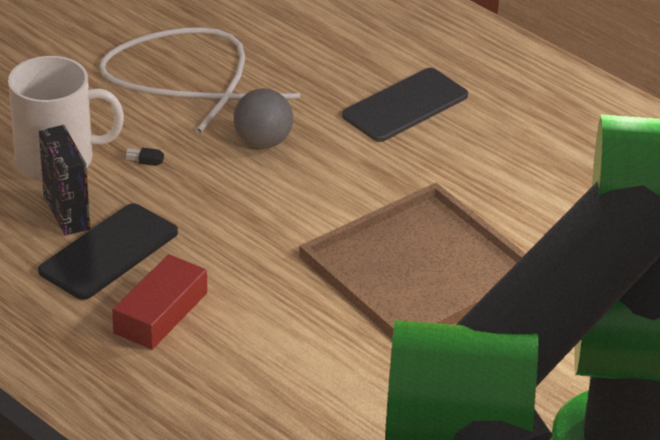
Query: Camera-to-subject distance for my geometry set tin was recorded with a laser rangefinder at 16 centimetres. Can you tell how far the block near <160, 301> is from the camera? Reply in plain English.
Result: Measured from the camera, the block near <160, 301> is 216 centimetres away.
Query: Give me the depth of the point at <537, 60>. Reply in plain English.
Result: Measured from the camera, the point at <537, 60> is 255 centimetres away.
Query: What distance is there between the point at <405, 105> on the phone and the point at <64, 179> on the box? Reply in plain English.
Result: Measured point to point, the point at <405, 105> on the phone and the point at <64, 179> on the box are 44 centimetres apart.
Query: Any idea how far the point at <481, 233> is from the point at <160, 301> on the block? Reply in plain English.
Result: The straight-line distance between the point at <160, 301> on the block and the point at <481, 233> is 37 centimetres.
